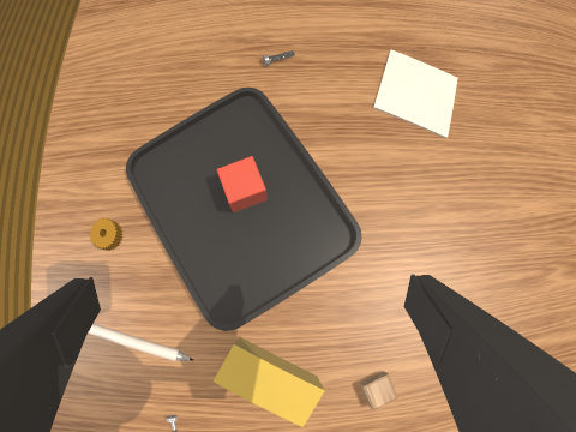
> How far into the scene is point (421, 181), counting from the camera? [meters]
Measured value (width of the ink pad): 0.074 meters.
0.307 meters
